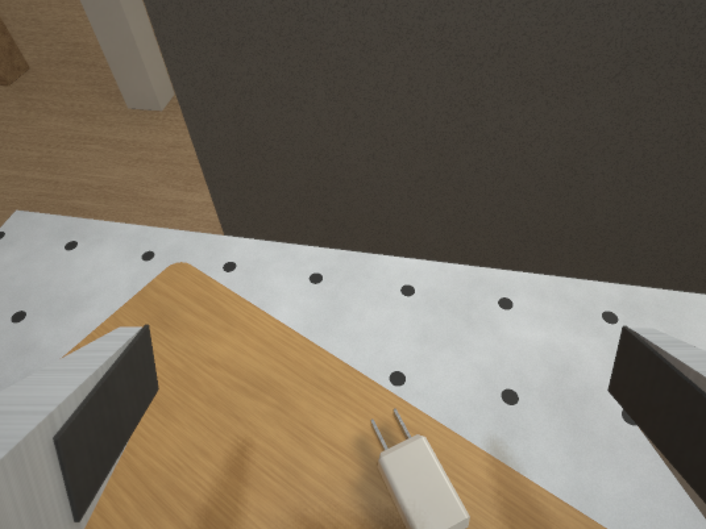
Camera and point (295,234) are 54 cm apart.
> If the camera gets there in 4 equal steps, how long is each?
13.5 cm
